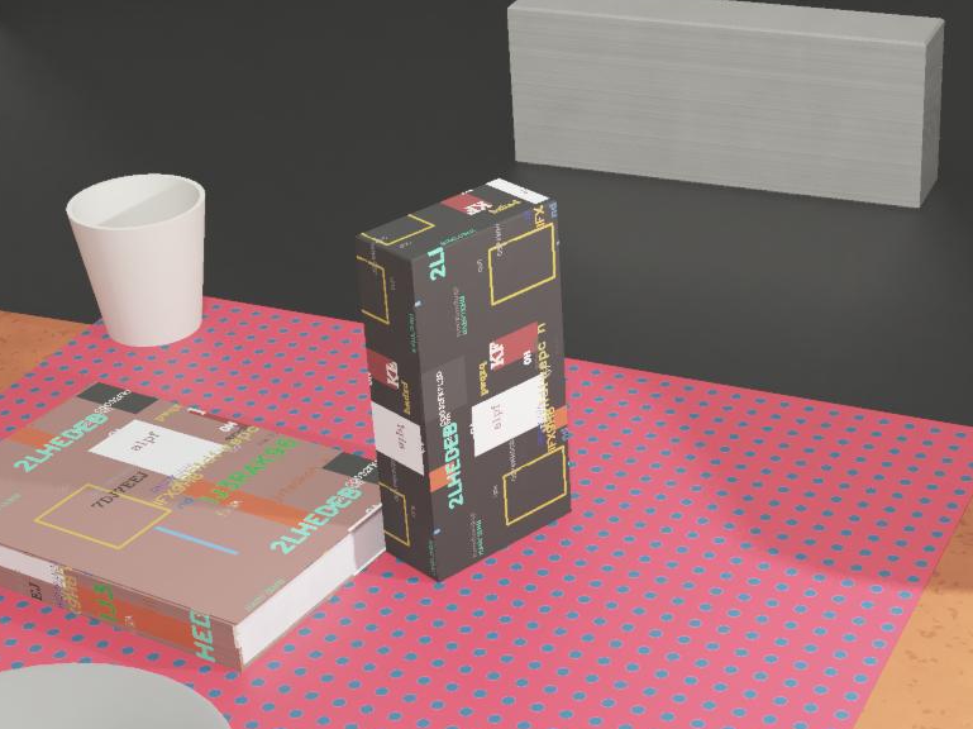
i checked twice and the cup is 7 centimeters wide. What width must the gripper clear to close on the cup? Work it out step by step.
Physical span = 7.0 cm, as given
There's nothing to calculate: the width is 7.0 cm.
